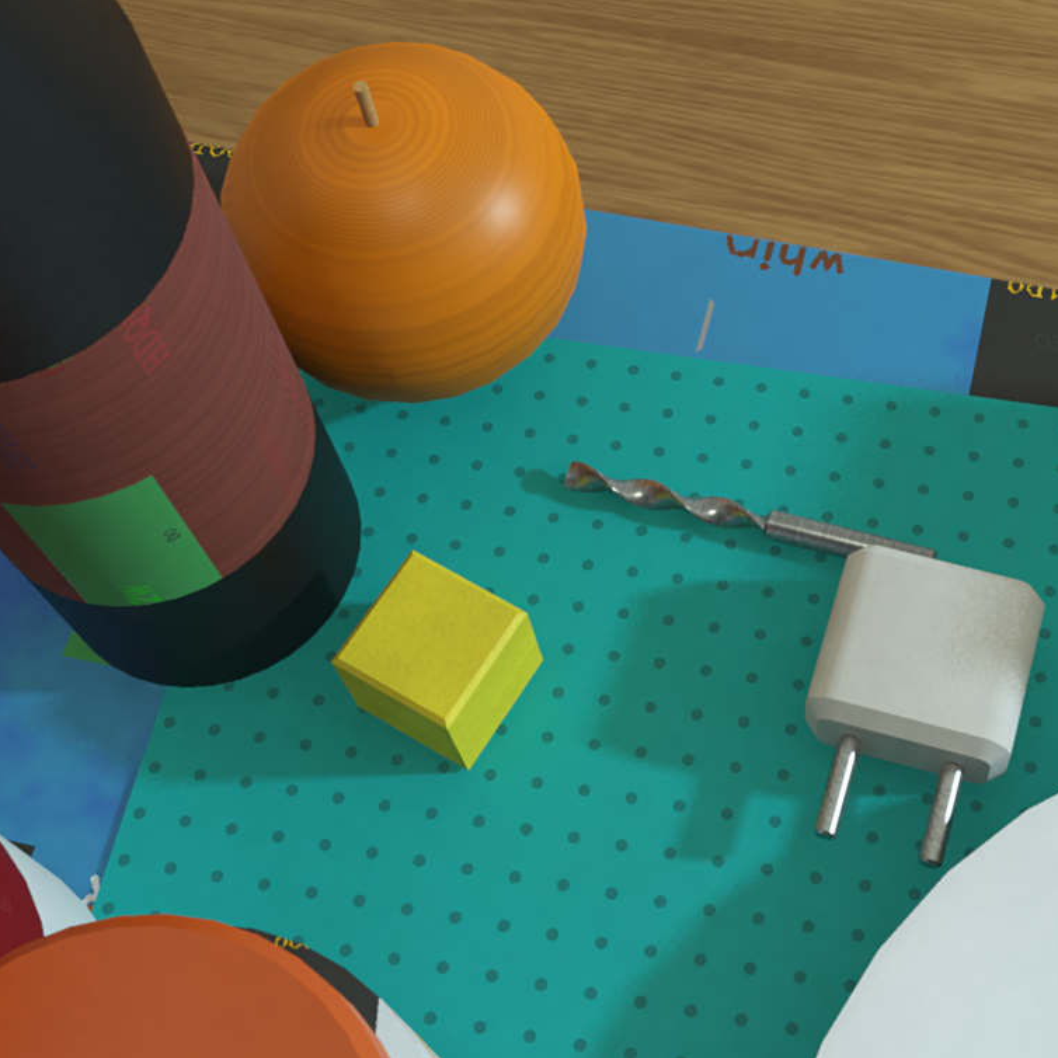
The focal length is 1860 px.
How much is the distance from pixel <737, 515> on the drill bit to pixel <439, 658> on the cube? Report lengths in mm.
~67 mm
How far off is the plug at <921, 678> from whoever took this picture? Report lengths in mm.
~332 mm
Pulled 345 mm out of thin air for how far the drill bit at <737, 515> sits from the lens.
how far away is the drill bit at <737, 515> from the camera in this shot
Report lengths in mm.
~364 mm
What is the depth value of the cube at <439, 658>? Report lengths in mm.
~330 mm
